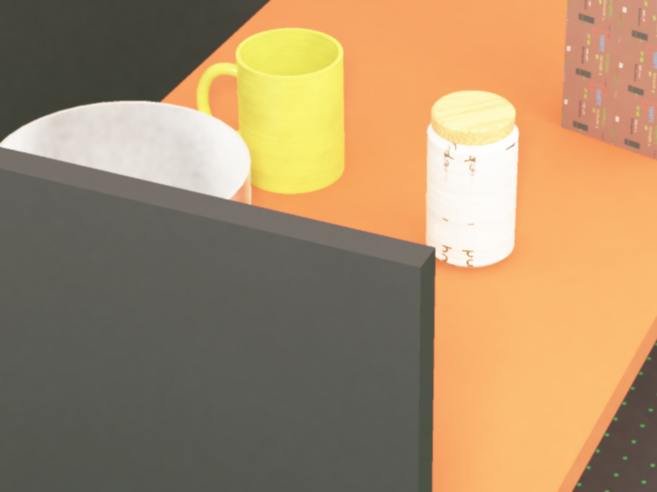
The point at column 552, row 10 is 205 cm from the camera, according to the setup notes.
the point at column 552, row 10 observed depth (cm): 205
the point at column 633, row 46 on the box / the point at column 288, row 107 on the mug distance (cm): 30
